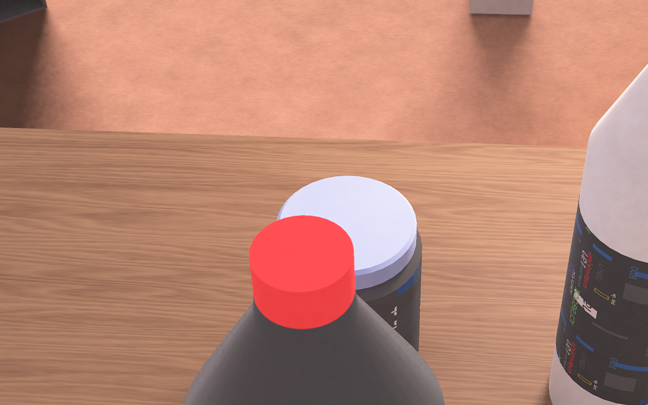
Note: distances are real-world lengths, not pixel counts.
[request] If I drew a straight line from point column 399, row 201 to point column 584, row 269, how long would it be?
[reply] 4.4 in
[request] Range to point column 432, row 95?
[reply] 84.2 in
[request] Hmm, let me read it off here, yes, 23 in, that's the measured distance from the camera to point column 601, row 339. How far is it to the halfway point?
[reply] 11.5 in
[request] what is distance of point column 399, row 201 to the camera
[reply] 24.7 in
